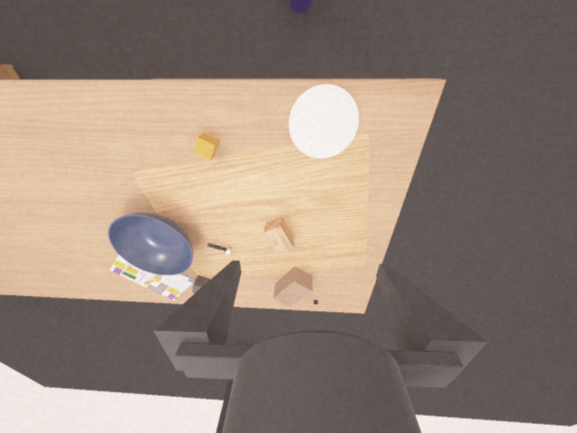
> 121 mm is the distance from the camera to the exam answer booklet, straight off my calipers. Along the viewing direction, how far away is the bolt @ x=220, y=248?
468 mm
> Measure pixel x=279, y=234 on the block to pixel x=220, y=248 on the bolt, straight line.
147 mm
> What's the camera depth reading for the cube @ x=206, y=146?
327 mm
